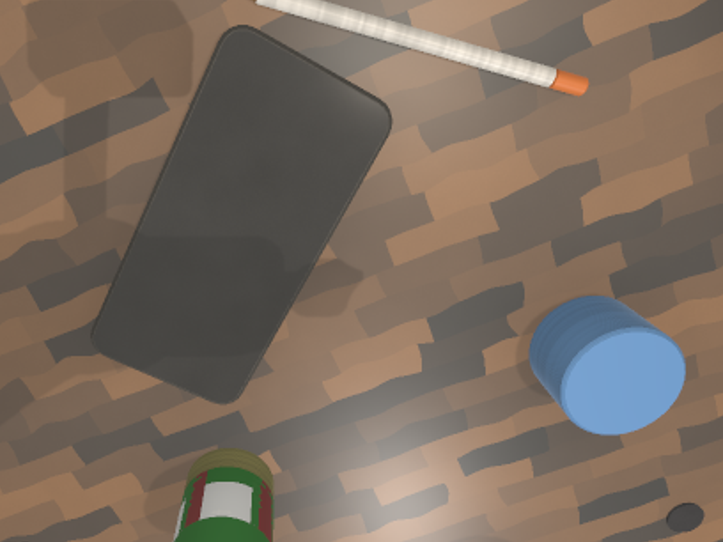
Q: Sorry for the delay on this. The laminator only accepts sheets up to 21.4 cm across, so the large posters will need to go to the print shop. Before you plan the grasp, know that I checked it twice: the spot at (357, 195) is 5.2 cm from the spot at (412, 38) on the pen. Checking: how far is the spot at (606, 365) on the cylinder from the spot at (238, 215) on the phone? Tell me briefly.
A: 13.3 cm
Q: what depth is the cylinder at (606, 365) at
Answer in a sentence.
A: That's 21 cm.
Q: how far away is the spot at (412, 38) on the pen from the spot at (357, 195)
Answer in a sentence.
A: That's given as 5.2 cm.
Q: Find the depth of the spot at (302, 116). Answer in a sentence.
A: It's 19.2 cm away.
